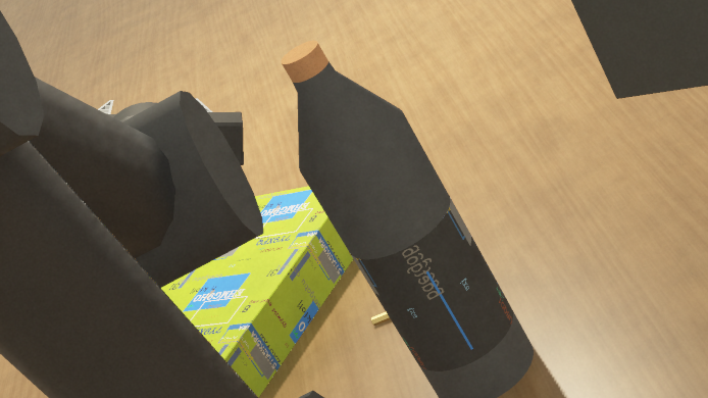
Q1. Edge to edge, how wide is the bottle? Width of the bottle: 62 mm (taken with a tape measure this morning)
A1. 62 mm

